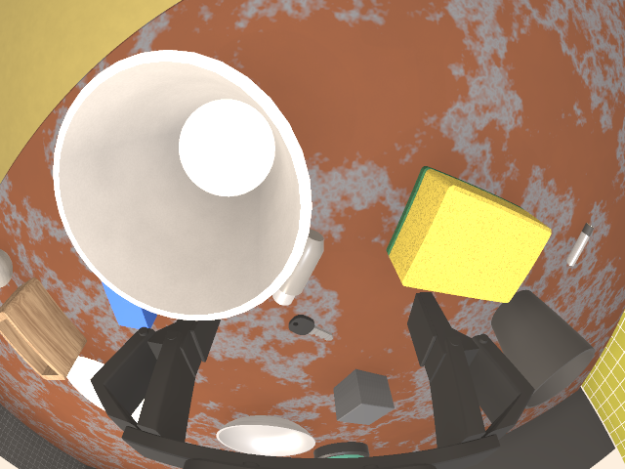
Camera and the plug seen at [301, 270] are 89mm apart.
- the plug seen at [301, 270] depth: 89mm
